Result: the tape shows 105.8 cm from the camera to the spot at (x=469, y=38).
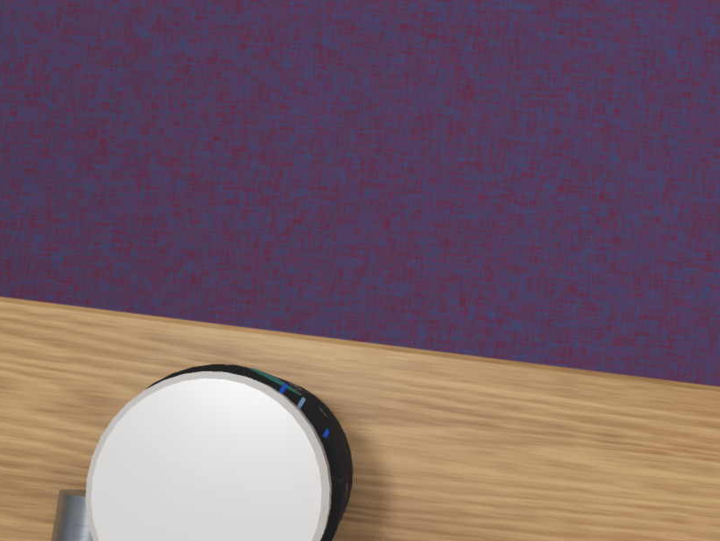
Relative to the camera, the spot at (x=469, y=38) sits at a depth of 105.8 cm.
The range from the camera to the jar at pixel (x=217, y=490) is 28.8 cm.
